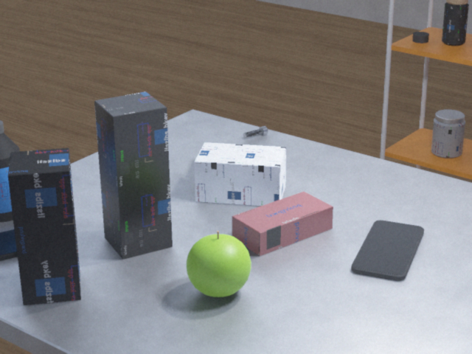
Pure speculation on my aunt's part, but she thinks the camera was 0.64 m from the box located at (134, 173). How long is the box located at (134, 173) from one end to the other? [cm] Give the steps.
Distance from the camera ≈ 124.3 cm
Endpoints: (129, 94), (141, 254)
Size in pixels = √((141 − 129)² + (254 − 94)²) = 160 px
Focal length ≈ 940 px
Physical size = distance from the camera × size in pixels / focal length = 124.3 × 160 / 940 = 21.2 cm
